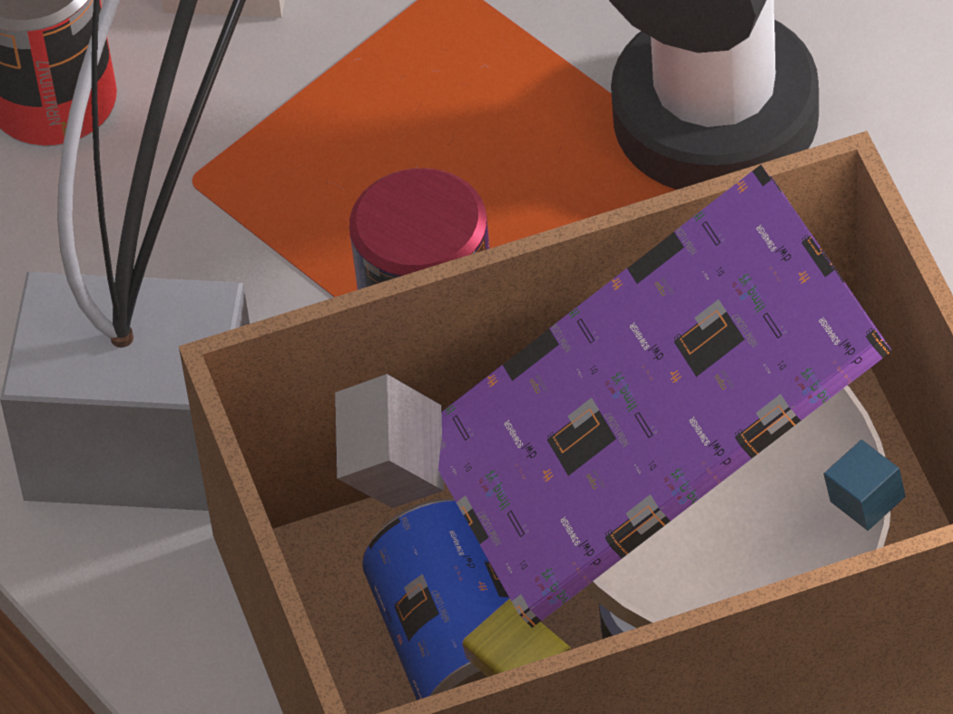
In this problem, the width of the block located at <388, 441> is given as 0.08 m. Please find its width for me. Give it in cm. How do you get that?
True span = 8.0 cm (from the question)
Answer: 8.0 cm
